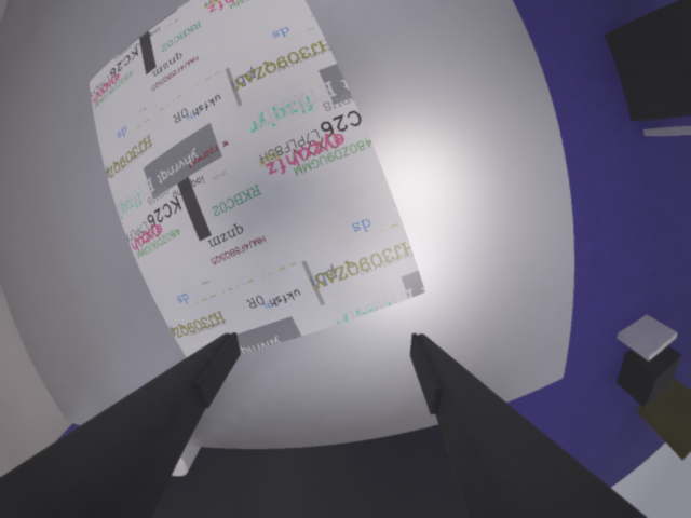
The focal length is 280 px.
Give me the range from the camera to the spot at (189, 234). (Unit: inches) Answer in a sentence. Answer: It's about 7 in away.
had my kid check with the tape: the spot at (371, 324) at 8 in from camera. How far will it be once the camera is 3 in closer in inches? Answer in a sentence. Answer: That comes to 5 in.
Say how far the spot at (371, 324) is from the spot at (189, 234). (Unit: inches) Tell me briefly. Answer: 6 in
